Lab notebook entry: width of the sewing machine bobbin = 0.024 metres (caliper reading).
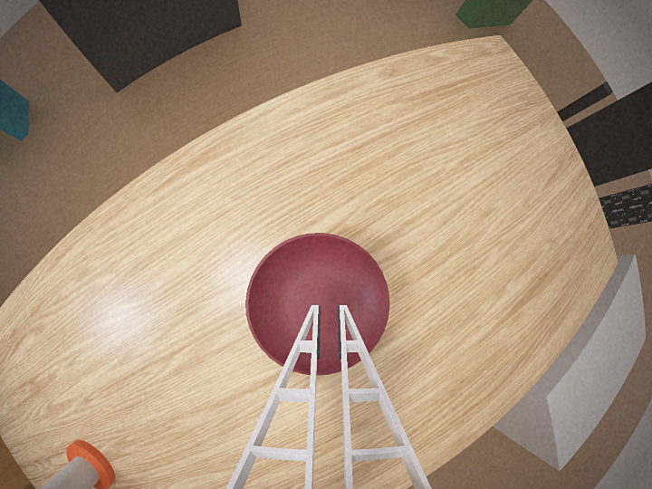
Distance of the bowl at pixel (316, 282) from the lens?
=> About 0.294 metres.
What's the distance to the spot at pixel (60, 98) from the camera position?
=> Somewhere near 1.103 metres.
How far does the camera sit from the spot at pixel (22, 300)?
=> Close to 0.24 metres.
